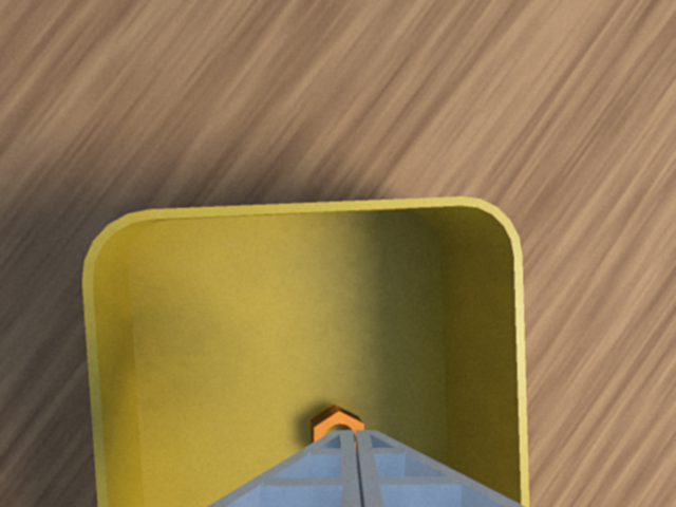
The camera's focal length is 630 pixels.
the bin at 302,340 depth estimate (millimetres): 205
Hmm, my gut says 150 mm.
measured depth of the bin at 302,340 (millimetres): 205
